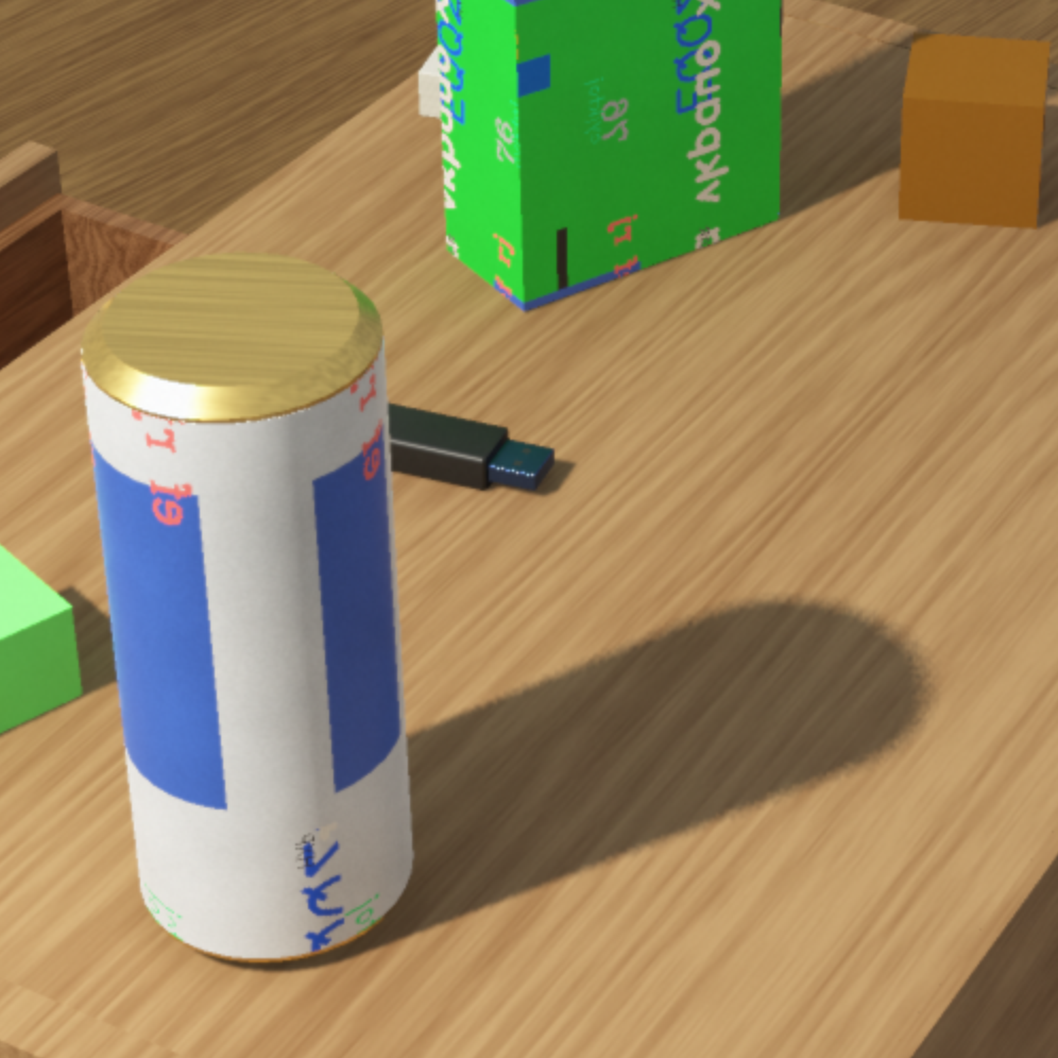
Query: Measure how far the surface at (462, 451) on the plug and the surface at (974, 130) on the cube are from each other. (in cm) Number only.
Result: 17.6
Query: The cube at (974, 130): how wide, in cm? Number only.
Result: 3.7
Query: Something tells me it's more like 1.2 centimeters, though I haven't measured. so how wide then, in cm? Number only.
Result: 3.7
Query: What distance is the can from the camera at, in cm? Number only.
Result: 60.5
